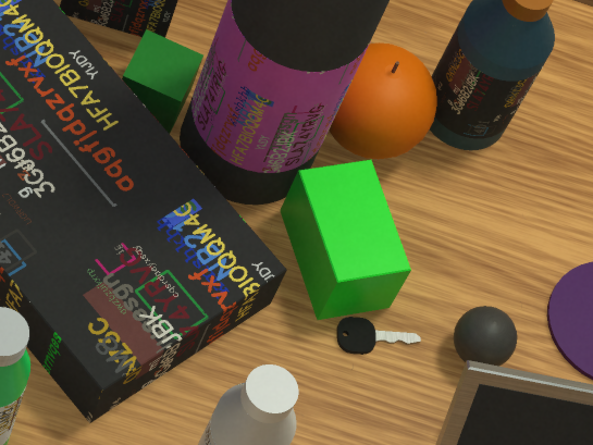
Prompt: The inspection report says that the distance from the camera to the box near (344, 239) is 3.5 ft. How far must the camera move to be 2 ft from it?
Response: 1.5 ft

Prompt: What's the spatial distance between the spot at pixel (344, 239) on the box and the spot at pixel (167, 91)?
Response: 0.4 ft

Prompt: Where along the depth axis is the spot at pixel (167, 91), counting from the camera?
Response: 3.6 ft

